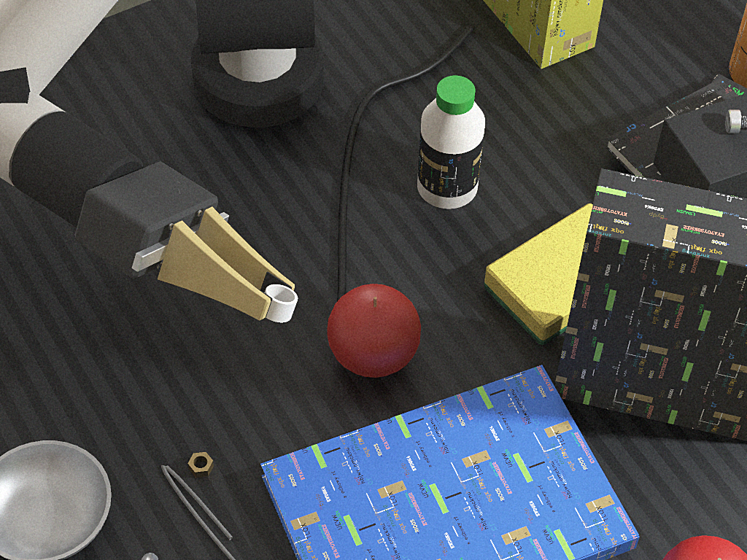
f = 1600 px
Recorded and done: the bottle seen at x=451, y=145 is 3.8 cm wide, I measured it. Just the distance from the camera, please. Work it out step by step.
Actual span: about 3.8 cm (as stated)
Edge pixels: (420, 139), (482, 144)
Span in pixels = sqrt((482 - 420)^2 + (144 - 139)^2) = 62 px
Depth = focal length * actual span / span in pixels = 1600 * 3.8 / 62 = 98.1 cm
